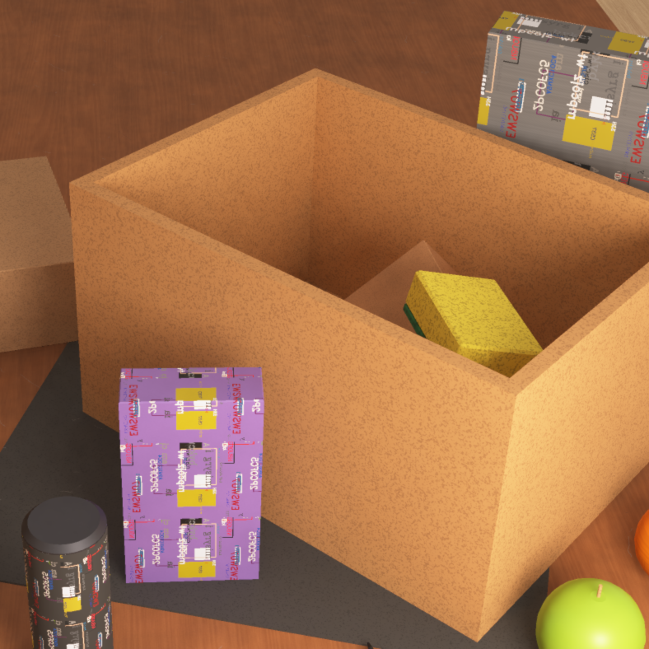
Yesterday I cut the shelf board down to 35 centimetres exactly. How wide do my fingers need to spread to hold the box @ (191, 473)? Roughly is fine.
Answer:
10 centimetres
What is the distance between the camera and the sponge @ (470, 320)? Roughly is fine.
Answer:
99 centimetres
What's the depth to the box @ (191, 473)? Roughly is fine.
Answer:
96 centimetres
